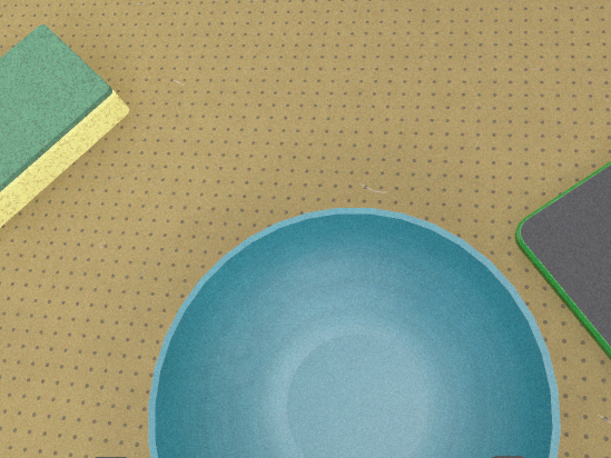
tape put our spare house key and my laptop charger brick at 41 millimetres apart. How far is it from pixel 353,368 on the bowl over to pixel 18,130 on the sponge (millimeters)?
234
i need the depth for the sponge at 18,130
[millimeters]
345
